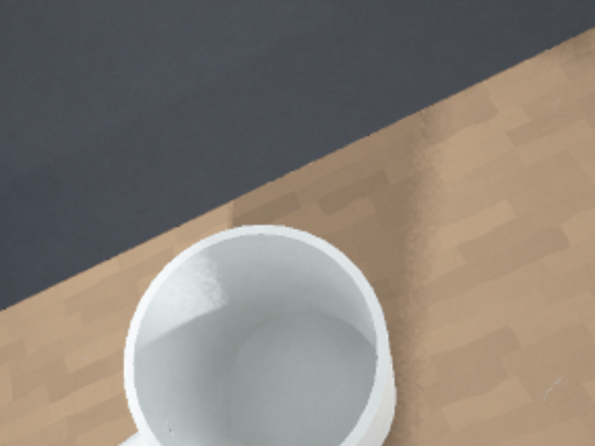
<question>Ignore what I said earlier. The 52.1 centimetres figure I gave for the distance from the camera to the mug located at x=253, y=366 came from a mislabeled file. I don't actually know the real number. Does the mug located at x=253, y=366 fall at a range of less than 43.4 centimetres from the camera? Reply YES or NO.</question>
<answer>YES</answer>
